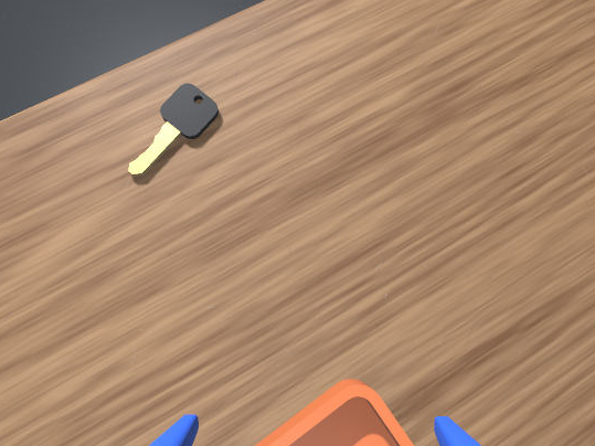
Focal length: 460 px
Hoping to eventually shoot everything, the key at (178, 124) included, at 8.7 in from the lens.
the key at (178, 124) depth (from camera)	8 in
